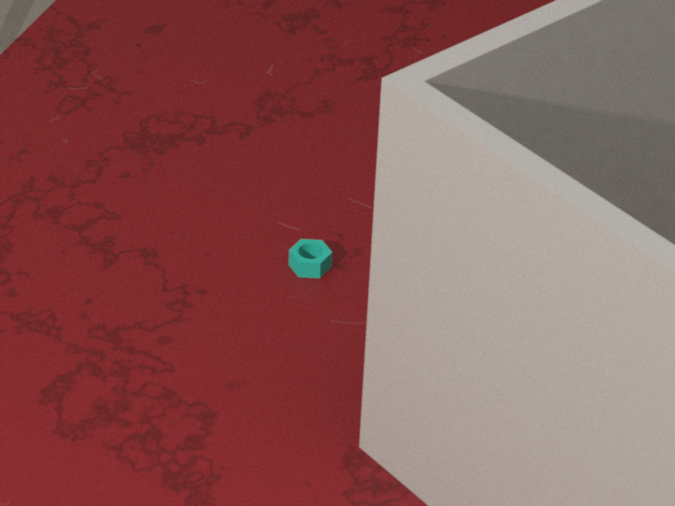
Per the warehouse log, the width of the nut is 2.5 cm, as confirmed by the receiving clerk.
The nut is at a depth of 111.8 cm.
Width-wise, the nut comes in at 2.5 cm.
